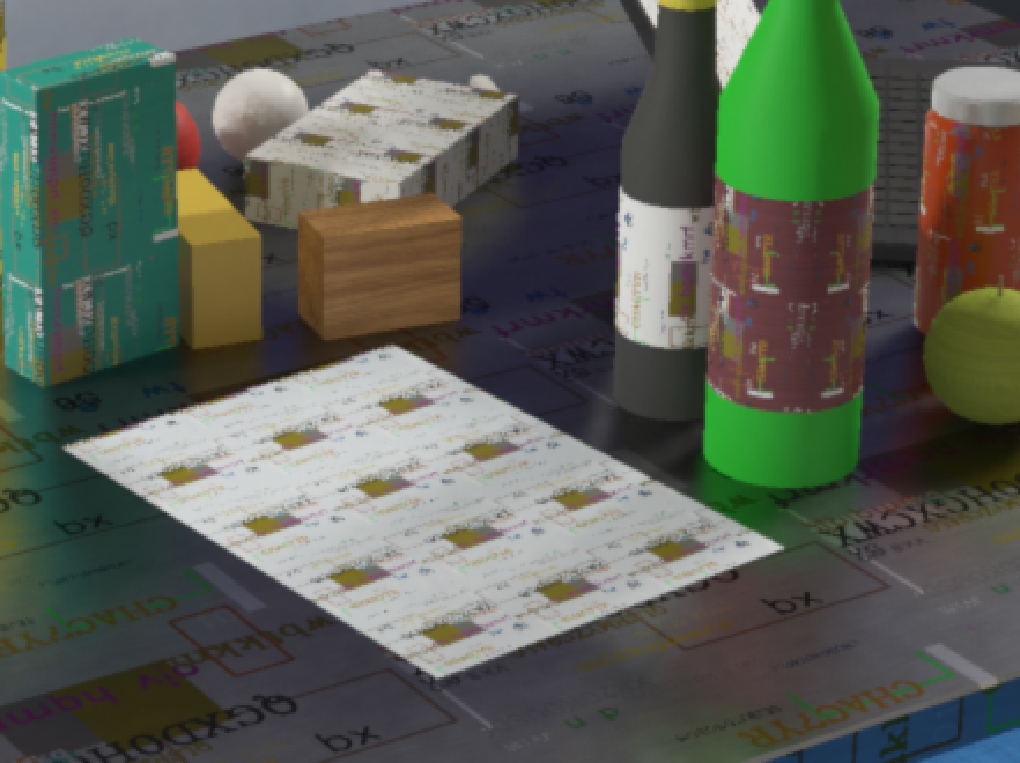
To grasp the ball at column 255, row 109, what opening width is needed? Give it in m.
0.05 m.
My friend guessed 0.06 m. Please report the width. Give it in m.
0.05 m.
